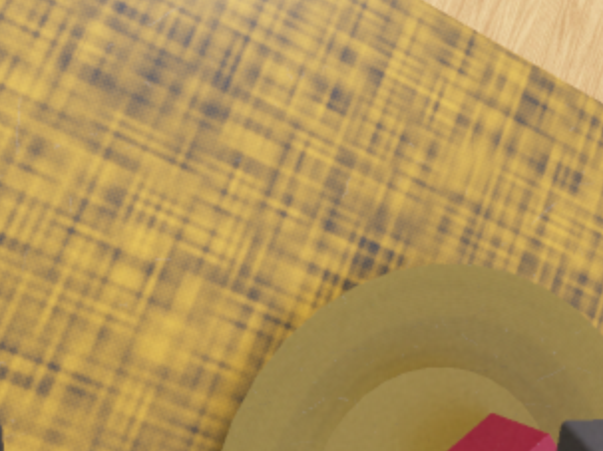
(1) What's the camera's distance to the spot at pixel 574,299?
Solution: 13in
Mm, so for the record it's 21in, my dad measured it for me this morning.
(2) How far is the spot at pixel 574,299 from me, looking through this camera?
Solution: 21in
